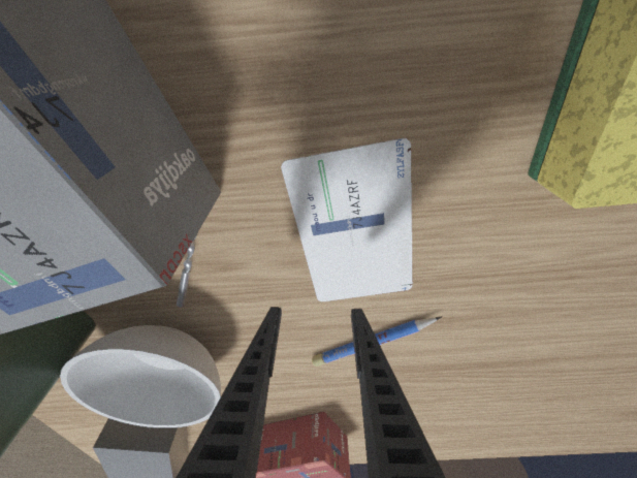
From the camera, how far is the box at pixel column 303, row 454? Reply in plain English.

Roughly 23.1 centimeters.

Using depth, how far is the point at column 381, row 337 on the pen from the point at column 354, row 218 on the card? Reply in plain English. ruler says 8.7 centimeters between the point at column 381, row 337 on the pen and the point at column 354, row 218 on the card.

The stated value is 8.7 centimeters.

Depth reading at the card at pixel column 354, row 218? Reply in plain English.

Depth: 14 centimeters.

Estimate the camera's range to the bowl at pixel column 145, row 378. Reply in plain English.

The camera is 20.3 centimeters from the bowl at pixel column 145, row 378.

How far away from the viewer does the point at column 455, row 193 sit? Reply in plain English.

It's 13.4 centimeters away.

